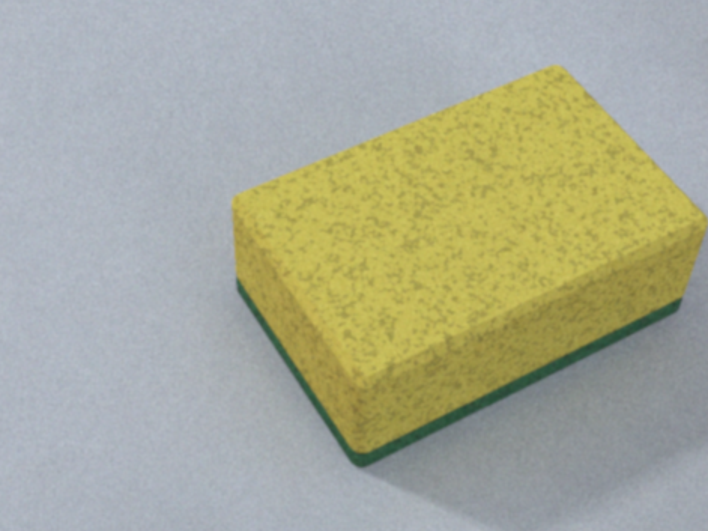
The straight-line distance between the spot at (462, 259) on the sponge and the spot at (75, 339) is 105 mm.
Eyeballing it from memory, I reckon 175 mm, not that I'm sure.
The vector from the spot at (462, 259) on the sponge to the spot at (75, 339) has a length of 105 mm.
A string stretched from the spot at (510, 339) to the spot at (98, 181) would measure 135 mm.
